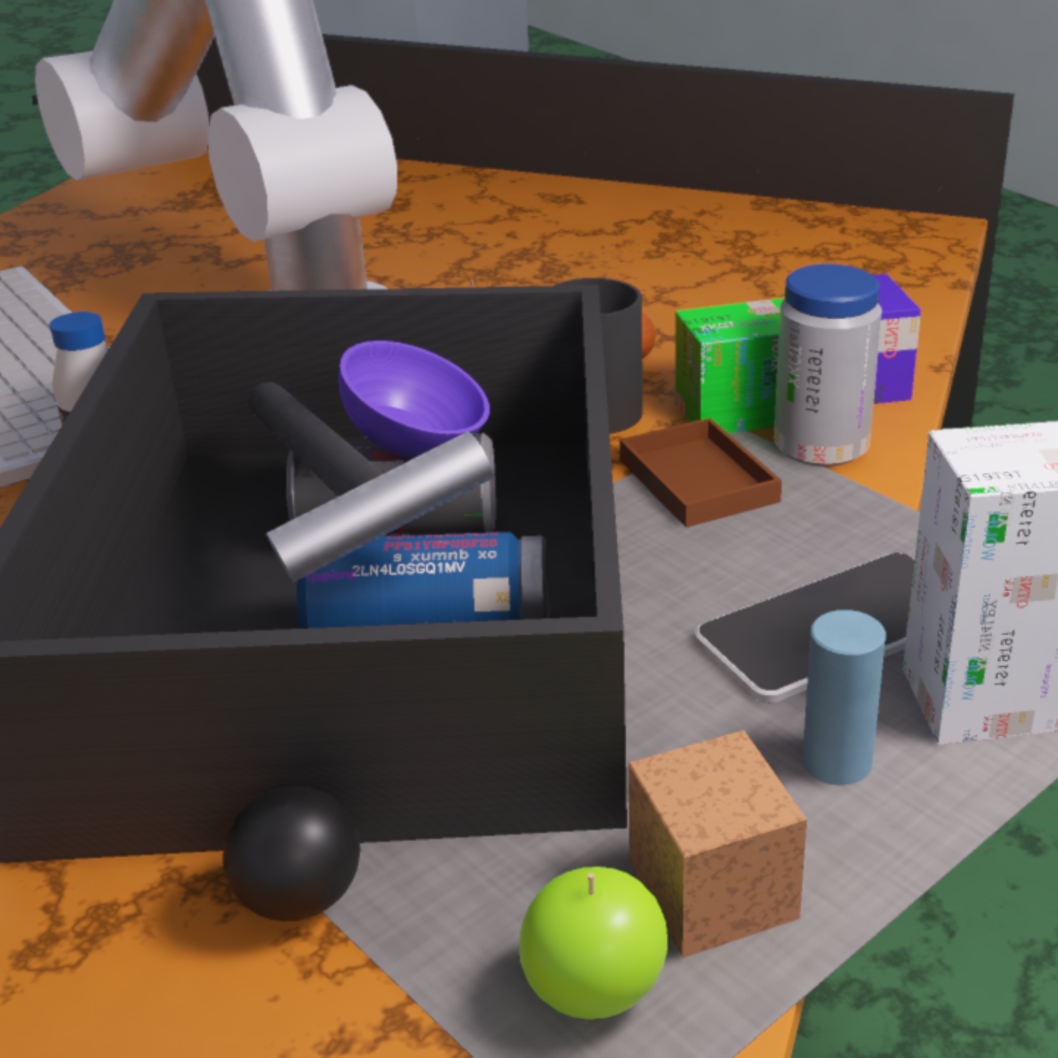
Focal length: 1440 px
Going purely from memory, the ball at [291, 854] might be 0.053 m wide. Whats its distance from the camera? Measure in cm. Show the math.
Real span ≈ 5.7 cm
Endpoints: (242, 903), (340, 806)
Span in pixels = √((340 − 242)² + (903 − 806)²) = 138 px
Distance from the camera = focal length × real span ÷ span in pixels = 1440 × 5.7 ÷ 138 = 59.5 cm
